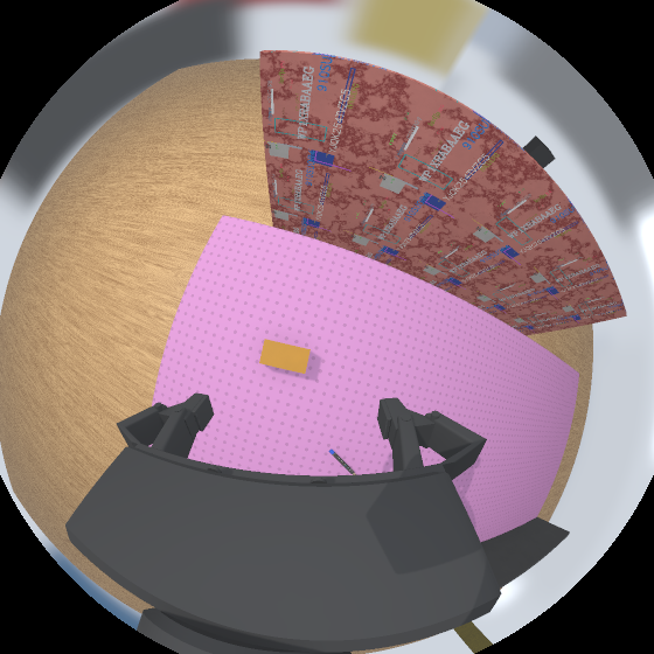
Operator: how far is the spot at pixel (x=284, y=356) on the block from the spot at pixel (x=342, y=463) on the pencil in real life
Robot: 243 mm
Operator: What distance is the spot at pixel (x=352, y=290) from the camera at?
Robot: 449 mm
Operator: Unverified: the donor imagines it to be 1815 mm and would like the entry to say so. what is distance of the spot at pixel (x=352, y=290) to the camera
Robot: 449 mm
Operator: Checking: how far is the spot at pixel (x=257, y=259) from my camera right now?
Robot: 430 mm
